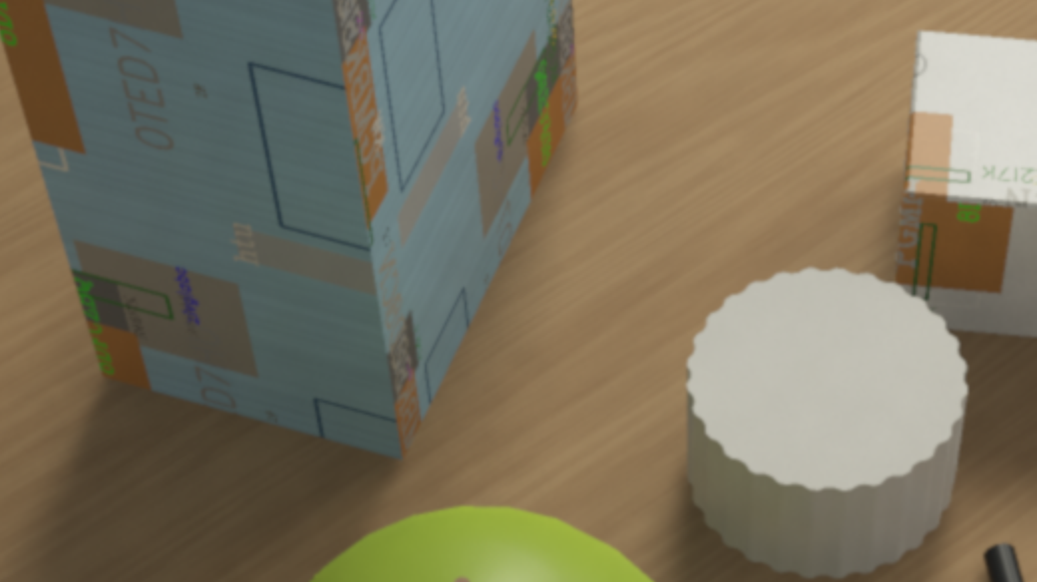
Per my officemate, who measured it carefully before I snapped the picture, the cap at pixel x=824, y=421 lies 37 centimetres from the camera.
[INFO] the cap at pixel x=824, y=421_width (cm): 3.8
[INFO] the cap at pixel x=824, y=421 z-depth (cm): 37
